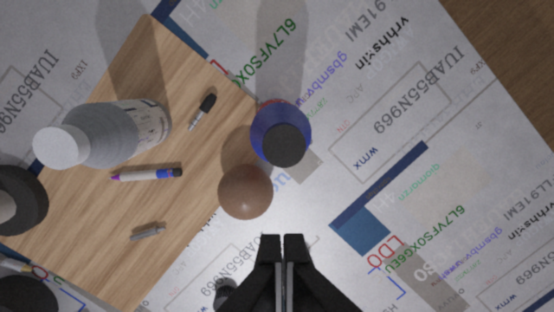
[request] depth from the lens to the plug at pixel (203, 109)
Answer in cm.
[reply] 30.9 cm
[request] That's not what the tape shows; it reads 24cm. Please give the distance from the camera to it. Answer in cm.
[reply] 24 cm
